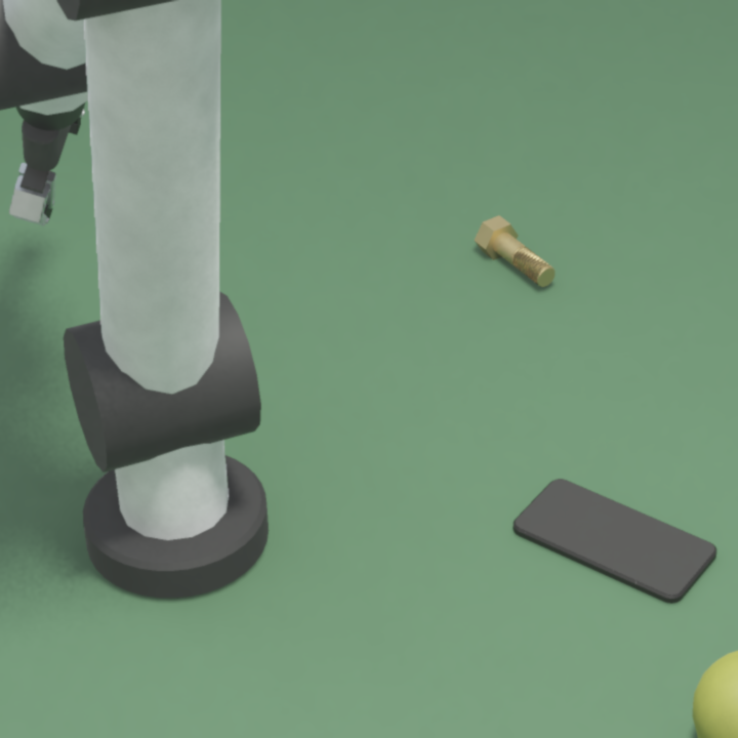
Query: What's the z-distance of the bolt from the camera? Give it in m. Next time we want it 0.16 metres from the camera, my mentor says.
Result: about 1.84 metres
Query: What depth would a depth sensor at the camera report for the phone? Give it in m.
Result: about 1.57 metres
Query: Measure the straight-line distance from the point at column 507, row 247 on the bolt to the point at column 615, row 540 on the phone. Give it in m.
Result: about 0.36 metres
